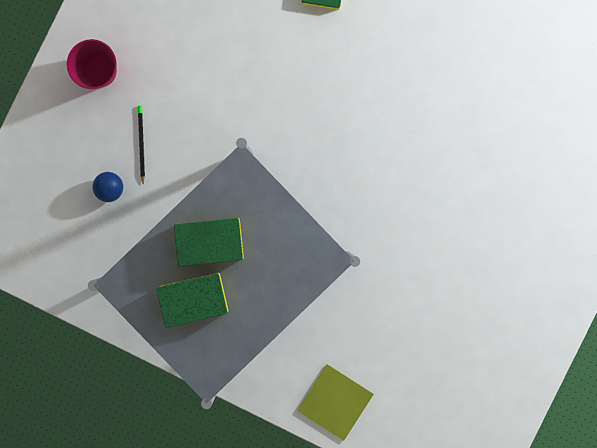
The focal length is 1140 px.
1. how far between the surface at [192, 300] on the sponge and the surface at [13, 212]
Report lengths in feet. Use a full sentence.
A straight line from the surface at [192, 300] on the sponge to the surface at [13, 212] would be 1.7 feet long.
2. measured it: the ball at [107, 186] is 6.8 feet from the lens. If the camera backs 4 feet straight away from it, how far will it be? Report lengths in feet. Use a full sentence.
It works out to 10.8 feet.
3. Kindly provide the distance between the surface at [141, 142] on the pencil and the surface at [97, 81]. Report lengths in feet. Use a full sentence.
As the crow flies, the surface at [141, 142] on the pencil to the surface at [97, 81] is 0.5 feet.
